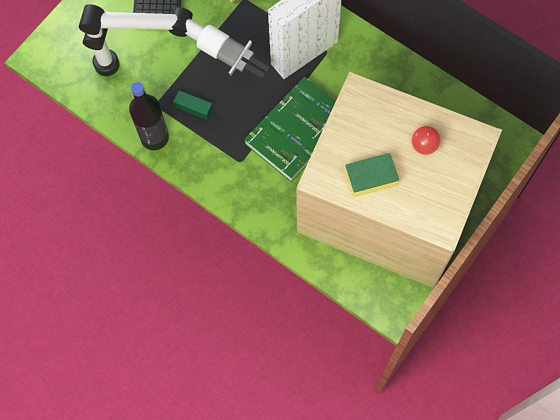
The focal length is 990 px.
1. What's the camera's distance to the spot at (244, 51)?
~2.55 m
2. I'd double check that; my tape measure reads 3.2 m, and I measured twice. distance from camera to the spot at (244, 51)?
3.2 m
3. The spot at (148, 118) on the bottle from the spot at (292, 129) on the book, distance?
~0.49 m
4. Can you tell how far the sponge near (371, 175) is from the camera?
~2.75 m
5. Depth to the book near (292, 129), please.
~3.25 m
